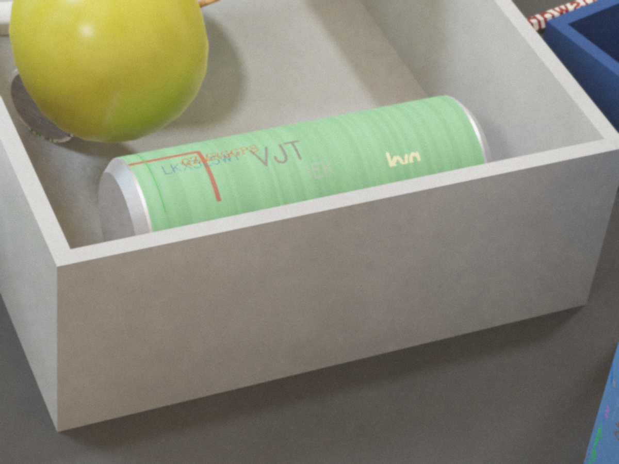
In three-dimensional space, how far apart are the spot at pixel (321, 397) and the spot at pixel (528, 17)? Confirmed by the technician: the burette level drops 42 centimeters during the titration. 25 centimeters.
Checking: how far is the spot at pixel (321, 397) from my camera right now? 62.8 centimeters.
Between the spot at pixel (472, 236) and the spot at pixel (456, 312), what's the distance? 3.6 centimeters.
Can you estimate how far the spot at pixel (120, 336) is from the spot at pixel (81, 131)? 9.3 centimeters.
